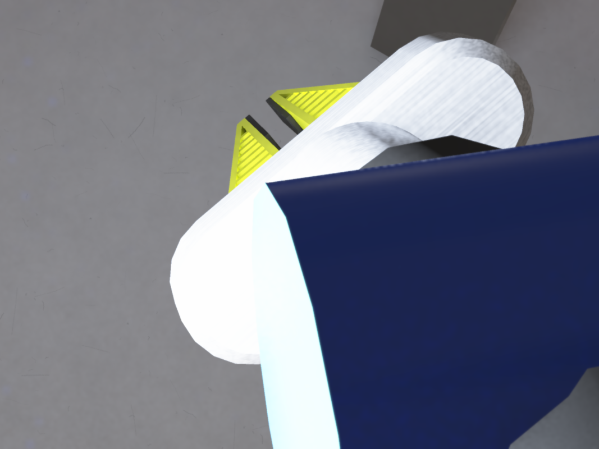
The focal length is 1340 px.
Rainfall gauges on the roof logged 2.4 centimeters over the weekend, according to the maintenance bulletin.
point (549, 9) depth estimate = 204.4 centimeters.
